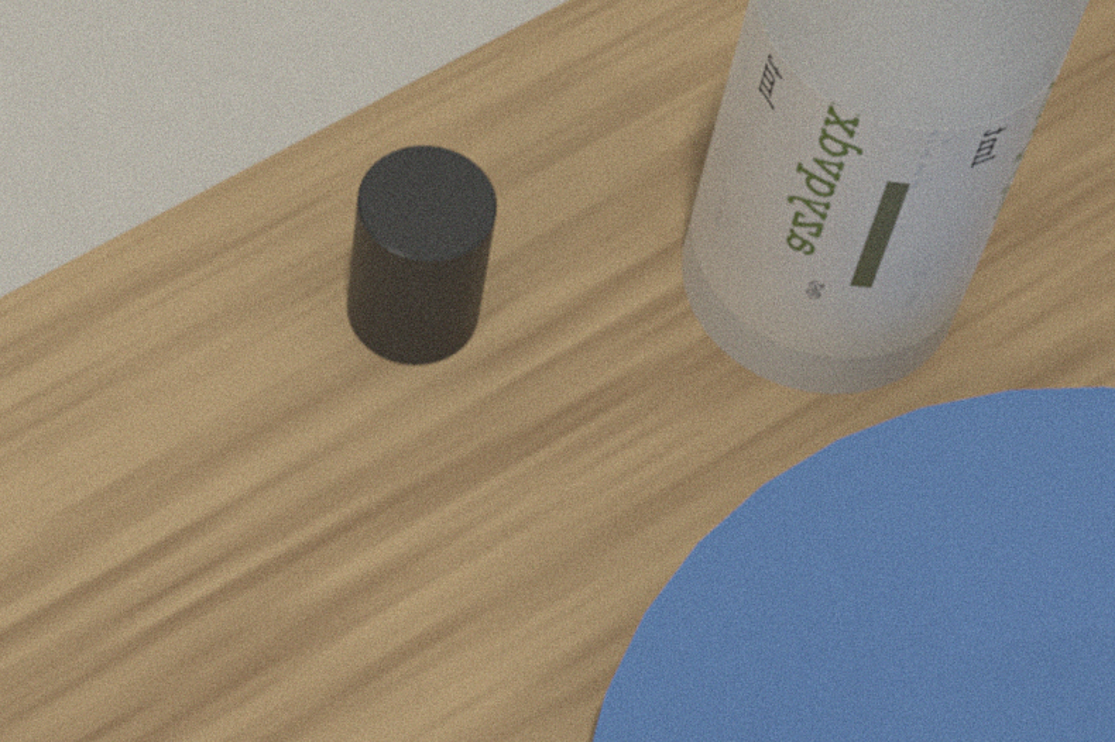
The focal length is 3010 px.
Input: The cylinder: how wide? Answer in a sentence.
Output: I'd say 2.8 cm.
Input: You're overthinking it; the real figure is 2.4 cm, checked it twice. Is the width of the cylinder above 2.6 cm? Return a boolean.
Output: false
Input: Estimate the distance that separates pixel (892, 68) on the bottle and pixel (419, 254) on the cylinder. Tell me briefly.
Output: Straight line: 9.4 cm.
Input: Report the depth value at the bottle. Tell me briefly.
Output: 47.3 cm.
